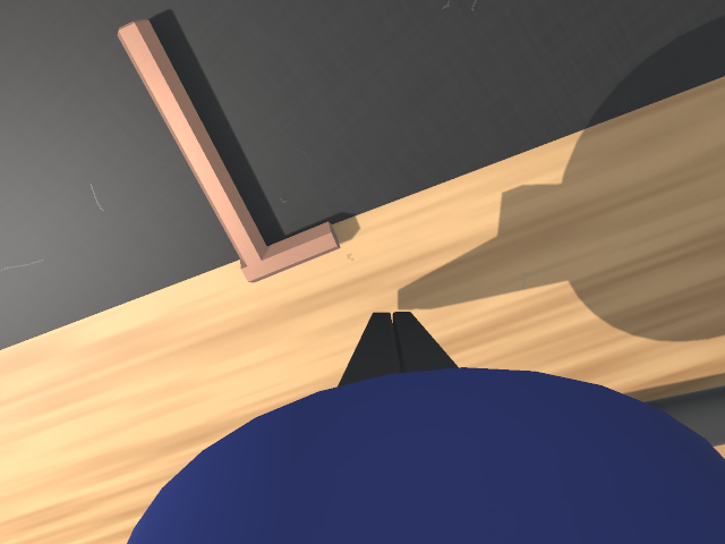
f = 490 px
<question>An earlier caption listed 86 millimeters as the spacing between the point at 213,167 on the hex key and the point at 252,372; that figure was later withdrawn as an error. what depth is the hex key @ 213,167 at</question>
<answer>approximately 119 millimeters</answer>
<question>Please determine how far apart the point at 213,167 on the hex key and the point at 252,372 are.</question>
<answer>approximately 65 millimeters</answer>
